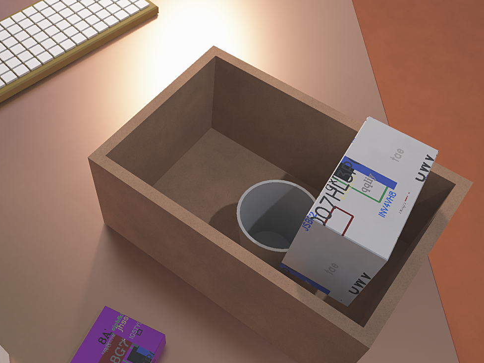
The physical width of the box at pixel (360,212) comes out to 67 mm.
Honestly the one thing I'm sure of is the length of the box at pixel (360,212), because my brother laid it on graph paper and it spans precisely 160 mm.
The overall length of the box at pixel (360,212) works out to 160 mm.
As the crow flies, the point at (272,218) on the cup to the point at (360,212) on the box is 172 mm.
